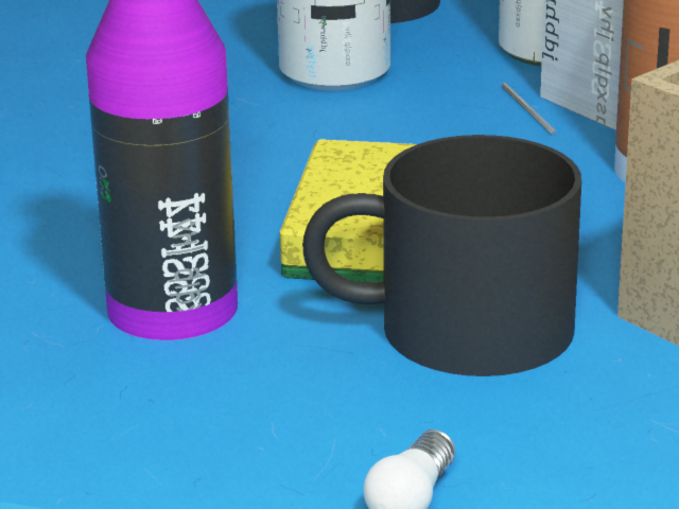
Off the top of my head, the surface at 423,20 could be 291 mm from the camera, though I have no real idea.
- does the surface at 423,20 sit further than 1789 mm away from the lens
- no
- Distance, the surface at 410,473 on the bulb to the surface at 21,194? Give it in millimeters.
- 363 mm
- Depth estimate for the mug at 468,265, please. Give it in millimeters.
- 820 mm
